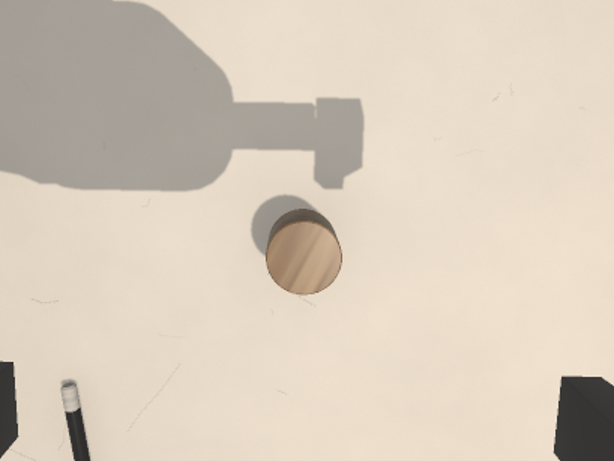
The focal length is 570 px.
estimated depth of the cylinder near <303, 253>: 8.9 inches
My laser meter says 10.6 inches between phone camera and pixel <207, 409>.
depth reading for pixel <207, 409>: 10.6 inches
